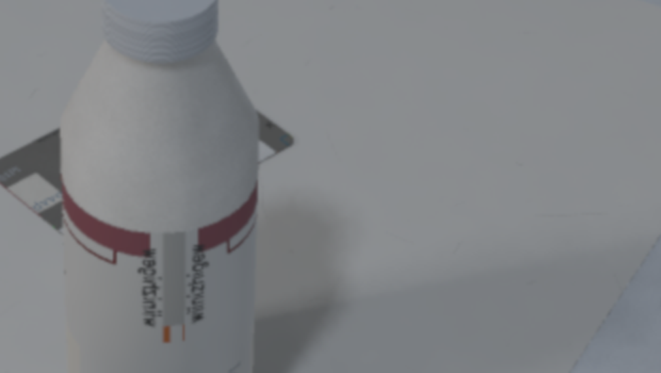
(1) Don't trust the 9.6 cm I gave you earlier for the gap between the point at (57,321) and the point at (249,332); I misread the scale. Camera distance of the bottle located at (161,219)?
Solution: 74.1 cm.
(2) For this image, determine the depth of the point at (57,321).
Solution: 84.6 cm.
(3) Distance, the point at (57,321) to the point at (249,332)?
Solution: 8 cm.
